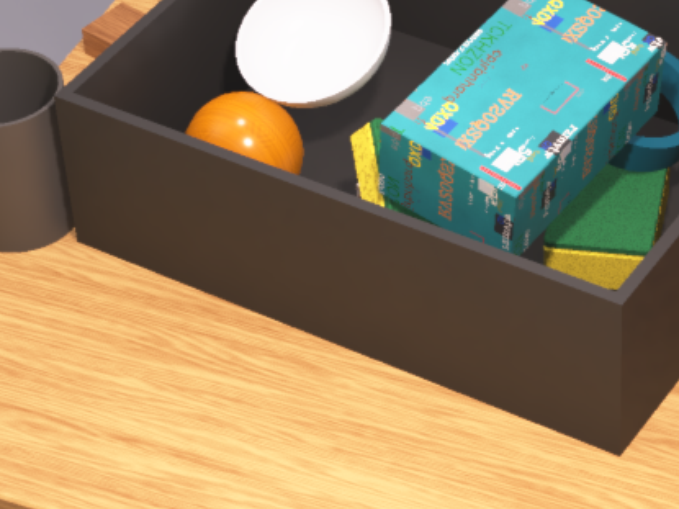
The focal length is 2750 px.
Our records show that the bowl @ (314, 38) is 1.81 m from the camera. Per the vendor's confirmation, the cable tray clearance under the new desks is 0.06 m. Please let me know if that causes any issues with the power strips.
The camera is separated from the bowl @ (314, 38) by 1.81 m.
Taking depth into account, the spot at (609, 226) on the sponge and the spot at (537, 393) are 0.14 m apart.
